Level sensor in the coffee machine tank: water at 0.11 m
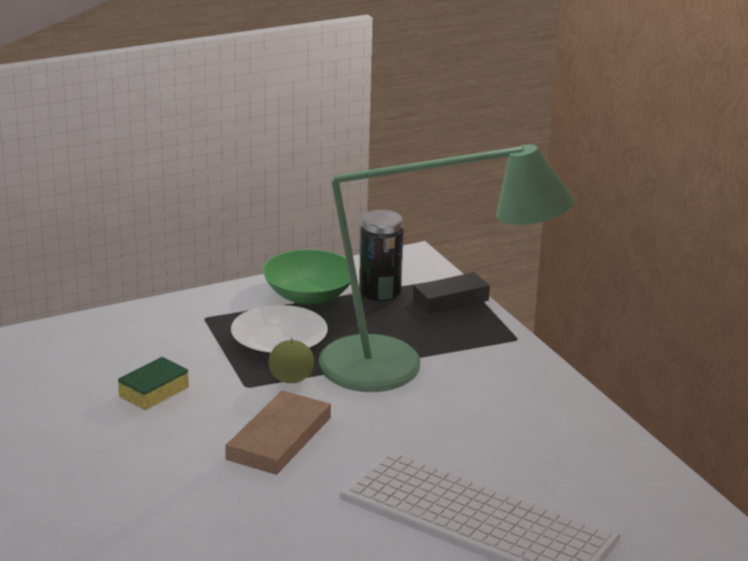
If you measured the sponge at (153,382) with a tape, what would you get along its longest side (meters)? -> 0.1 m
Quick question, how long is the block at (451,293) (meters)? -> 0.13 m
